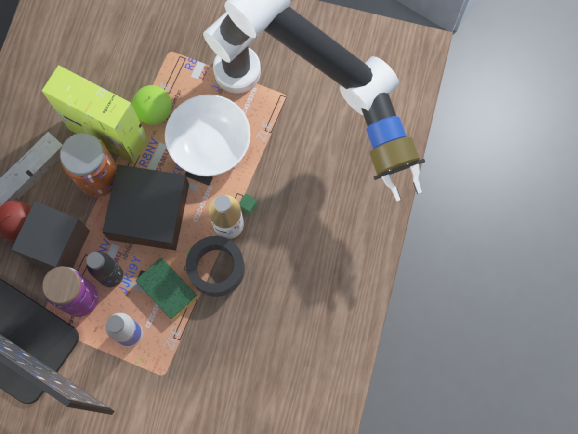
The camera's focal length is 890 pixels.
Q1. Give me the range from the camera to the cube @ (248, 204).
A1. 5.8 feet

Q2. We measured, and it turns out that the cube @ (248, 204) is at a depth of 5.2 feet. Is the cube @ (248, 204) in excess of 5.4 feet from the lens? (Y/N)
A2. N

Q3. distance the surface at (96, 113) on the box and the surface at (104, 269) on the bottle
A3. 0.8 feet

